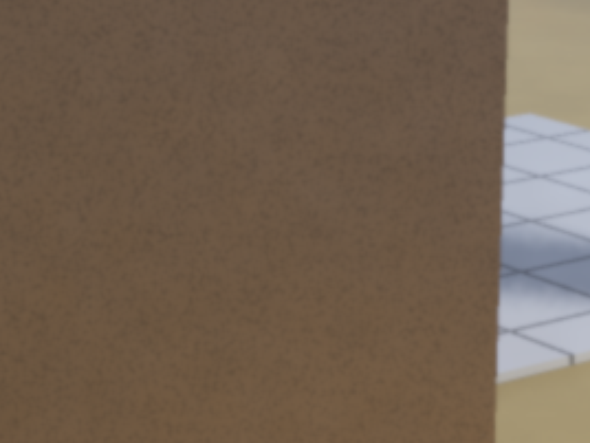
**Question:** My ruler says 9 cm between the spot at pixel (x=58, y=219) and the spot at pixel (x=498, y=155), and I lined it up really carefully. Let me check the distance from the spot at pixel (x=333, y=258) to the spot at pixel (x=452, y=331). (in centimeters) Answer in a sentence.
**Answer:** A string stretched from the spot at pixel (x=333, y=258) to the spot at pixel (x=452, y=331) would measure 3.1 cm.

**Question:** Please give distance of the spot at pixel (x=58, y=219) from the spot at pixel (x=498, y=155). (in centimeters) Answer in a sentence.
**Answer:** The segment joining the spot at pixel (x=58, y=219) and the spot at pixel (x=498, y=155) has a length of 9 cm.

